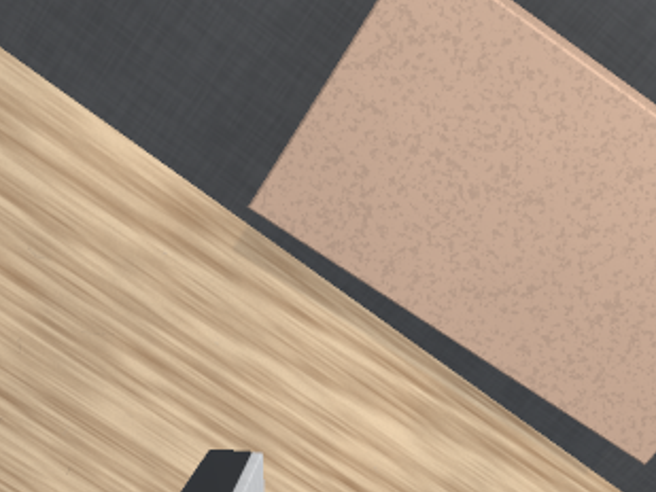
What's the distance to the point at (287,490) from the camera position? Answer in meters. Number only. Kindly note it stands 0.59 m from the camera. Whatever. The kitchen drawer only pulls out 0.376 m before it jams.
0.59
